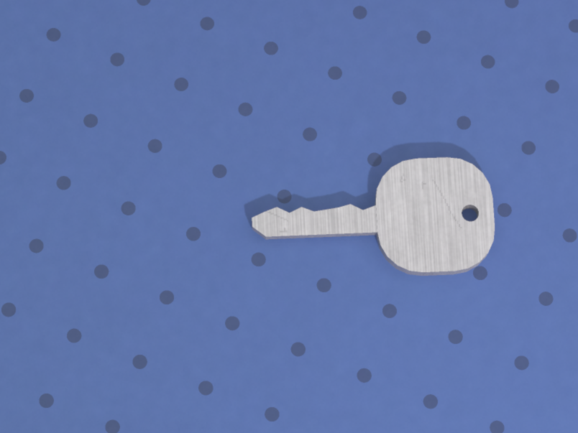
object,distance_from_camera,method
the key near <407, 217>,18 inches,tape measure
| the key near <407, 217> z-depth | 18 inches |
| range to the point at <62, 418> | 17.7 inches |
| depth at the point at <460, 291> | 18 inches |
